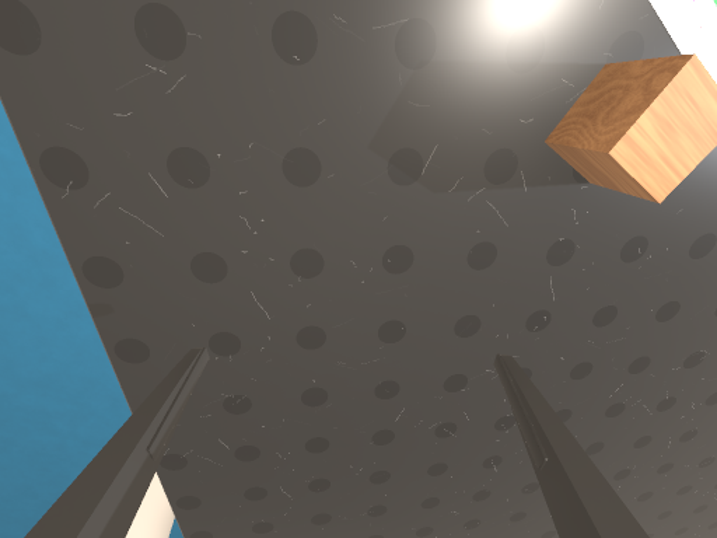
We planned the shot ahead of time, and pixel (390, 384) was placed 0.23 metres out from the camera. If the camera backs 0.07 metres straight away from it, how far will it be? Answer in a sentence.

That comes to 0.3 metres.

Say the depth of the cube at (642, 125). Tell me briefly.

Depth: 0.13 metres.

